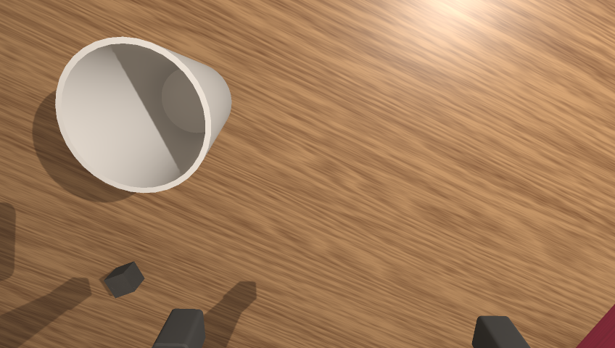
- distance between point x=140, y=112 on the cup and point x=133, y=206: 97 mm
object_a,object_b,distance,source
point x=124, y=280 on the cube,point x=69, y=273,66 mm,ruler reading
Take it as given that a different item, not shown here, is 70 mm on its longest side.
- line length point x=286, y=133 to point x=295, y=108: 21 mm
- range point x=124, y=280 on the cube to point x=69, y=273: 66 mm
